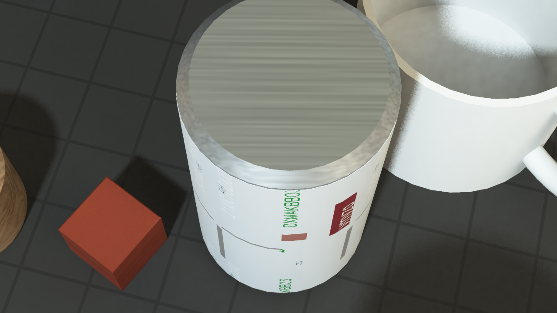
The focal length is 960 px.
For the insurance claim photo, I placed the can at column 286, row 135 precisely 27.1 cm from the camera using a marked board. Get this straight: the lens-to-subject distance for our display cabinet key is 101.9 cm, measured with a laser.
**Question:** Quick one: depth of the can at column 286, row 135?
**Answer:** You said it's 27.1 cm.

